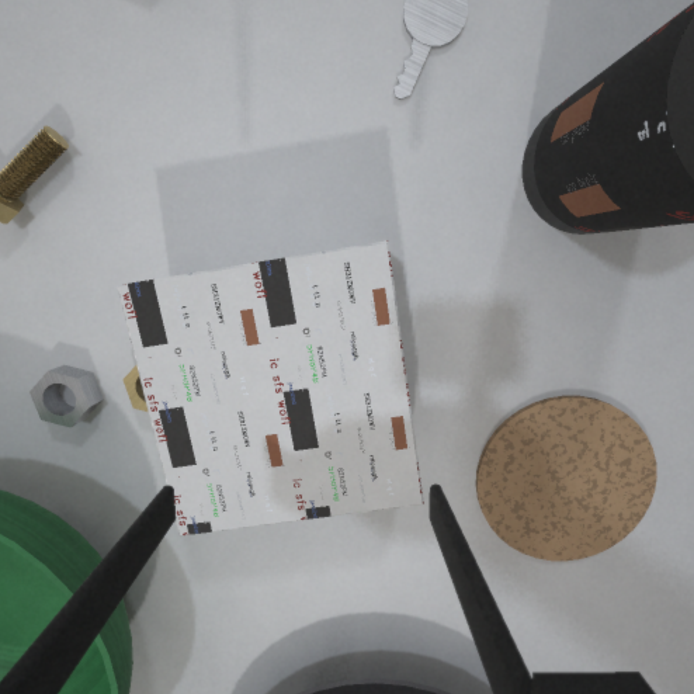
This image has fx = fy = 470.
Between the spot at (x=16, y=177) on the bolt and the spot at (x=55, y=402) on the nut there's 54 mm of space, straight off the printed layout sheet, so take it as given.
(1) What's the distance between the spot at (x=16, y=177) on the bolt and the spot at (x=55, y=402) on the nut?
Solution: 54 mm
